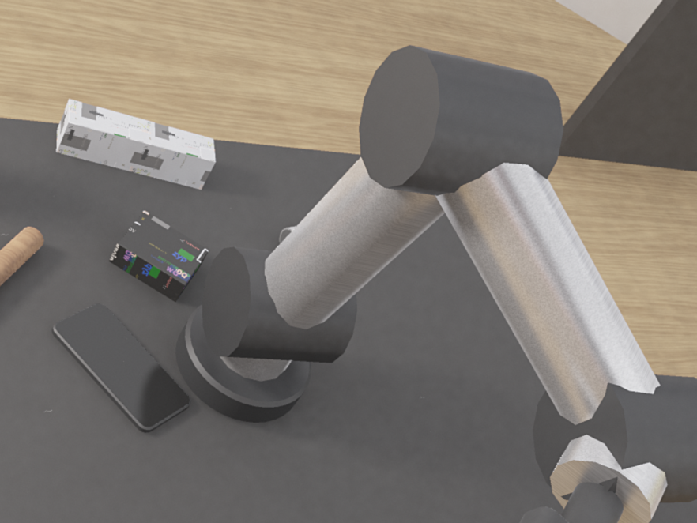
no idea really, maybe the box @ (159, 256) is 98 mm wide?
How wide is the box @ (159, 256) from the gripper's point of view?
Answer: Somewhere near 83 mm.
